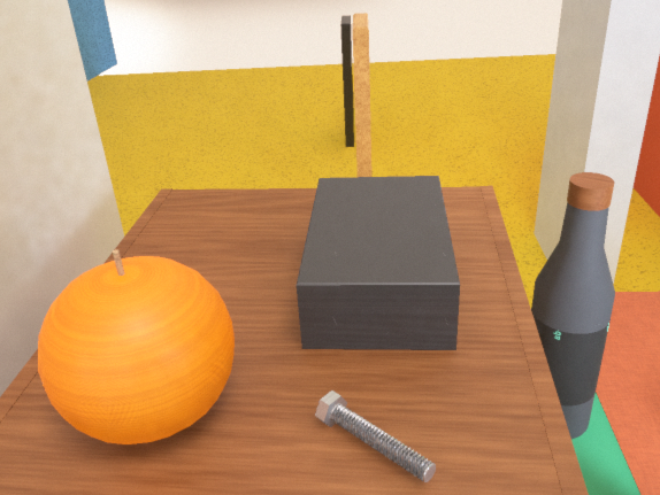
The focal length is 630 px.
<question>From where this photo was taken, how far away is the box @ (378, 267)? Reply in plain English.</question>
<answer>The camera sees the box @ (378, 267) at a depth of 29.7 centimeters.</answer>
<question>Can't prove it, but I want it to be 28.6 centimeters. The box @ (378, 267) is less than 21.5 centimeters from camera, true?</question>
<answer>no</answer>
